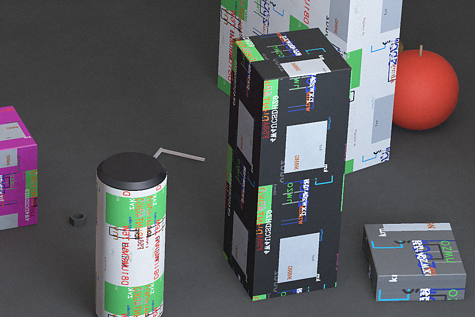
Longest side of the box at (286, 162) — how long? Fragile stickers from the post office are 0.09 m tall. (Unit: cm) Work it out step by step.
Distance from the camera: about 183.4 cm
Edge pixels: (281, 295), (293, 30)
Size in pixels = sqrt((293 - 281)^2 + (295 - 30)^2) = 265 px
Focal length: about 2320 px
Physical size = distance from the camera * size in pixels / focal length = 183.4 * 265 / 2320 = 20.9 cm
